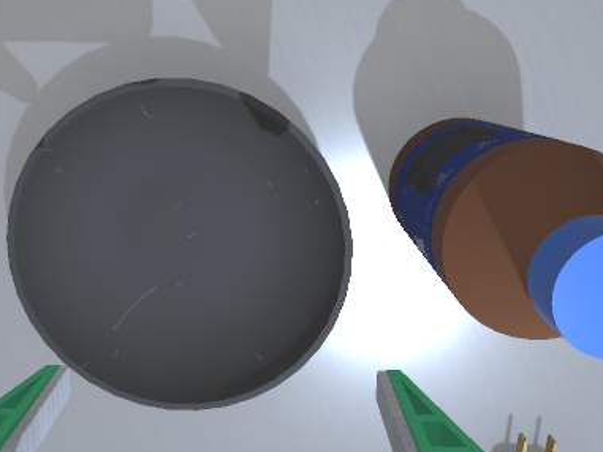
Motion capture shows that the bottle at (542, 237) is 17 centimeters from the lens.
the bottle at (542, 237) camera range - 17 centimeters
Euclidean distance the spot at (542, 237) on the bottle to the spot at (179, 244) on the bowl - 18 centimeters
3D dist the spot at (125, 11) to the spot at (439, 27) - 15 centimeters
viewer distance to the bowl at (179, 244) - 29 centimeters
